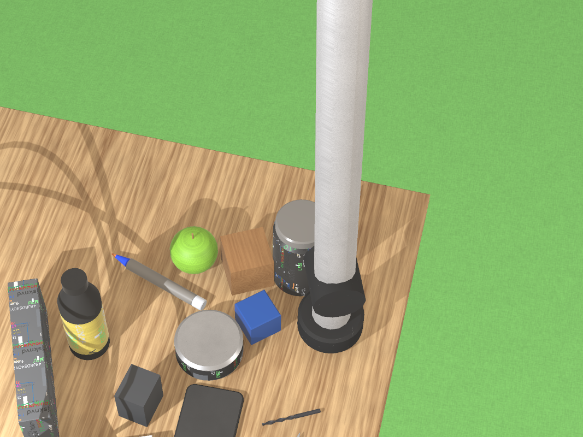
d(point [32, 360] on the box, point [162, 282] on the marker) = 0.21 metres
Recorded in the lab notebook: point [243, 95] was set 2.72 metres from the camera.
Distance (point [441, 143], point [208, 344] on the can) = 1.24 metres
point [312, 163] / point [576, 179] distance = 0.56 metres
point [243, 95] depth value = 2.72 metres
